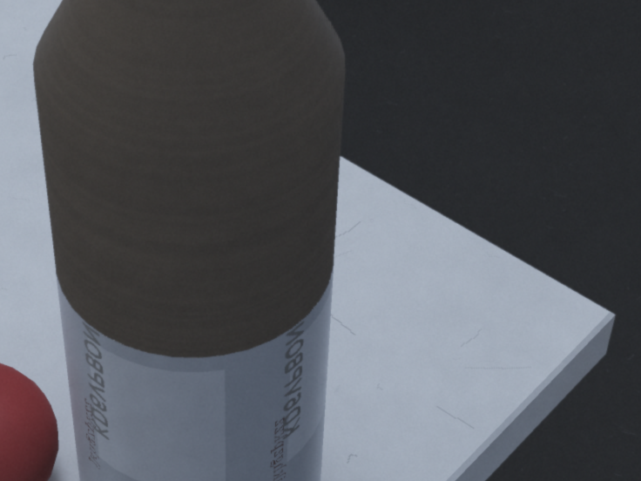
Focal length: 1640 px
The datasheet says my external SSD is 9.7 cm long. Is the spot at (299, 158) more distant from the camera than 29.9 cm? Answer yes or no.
yes
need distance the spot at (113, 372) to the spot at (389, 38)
approximately 152.1 cm
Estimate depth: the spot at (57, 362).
approximately 68.6 cm
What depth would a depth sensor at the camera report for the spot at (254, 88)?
approximately 43.1 cm
